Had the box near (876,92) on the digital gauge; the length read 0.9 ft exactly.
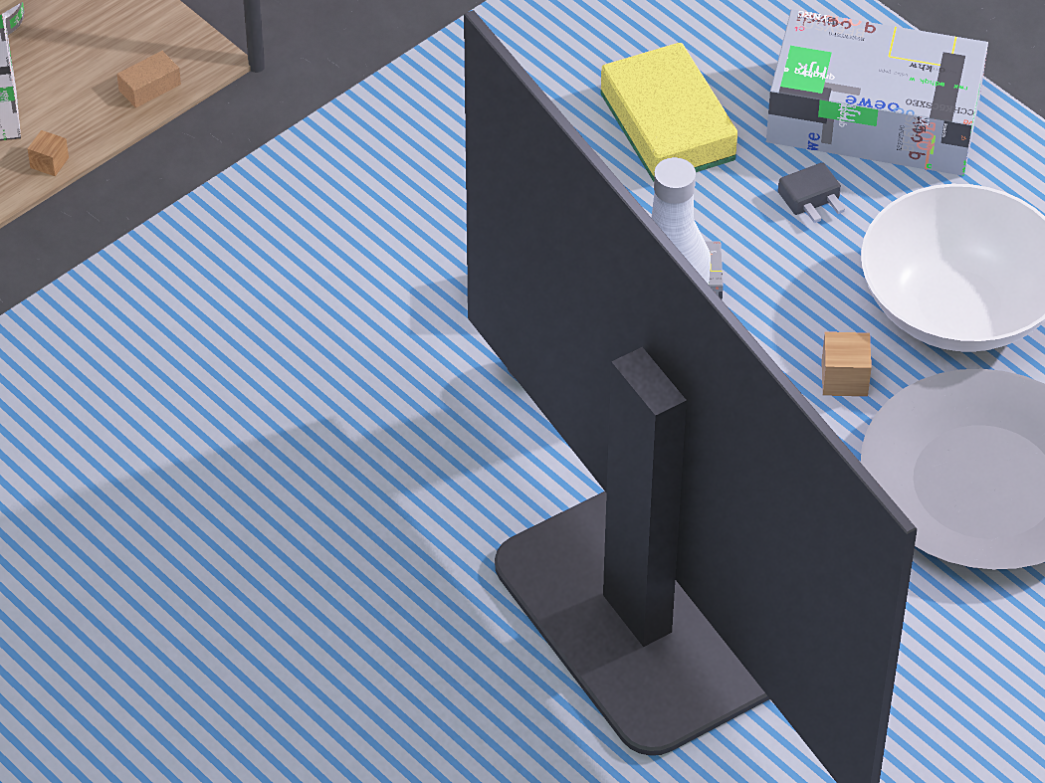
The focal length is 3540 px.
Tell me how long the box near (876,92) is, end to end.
0.9 ft
